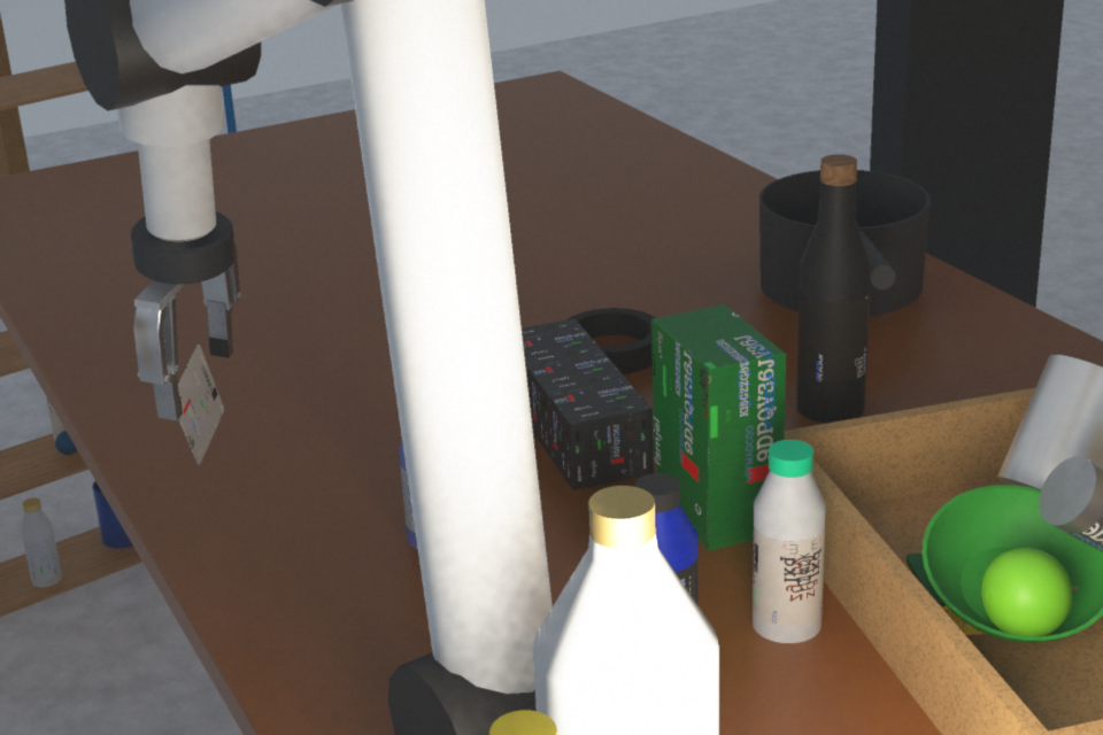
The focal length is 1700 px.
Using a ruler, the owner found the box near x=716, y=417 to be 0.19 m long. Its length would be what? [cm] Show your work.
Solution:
Actual size = 19.0 cm, as given
So the length is 19.0 cm.
